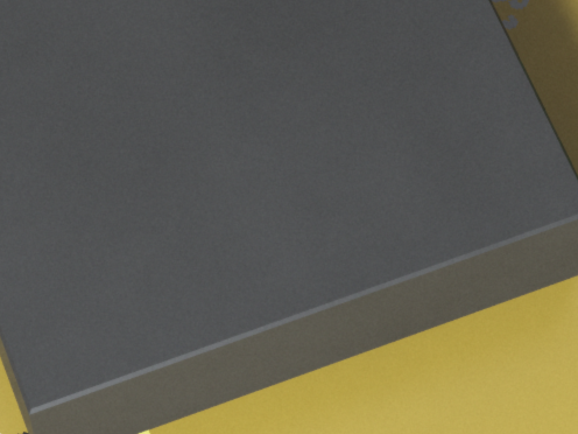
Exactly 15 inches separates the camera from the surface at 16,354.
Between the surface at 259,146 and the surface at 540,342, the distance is 2.2 inches.
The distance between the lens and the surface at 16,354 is 15 inches.
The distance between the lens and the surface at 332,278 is 15.2 inches.
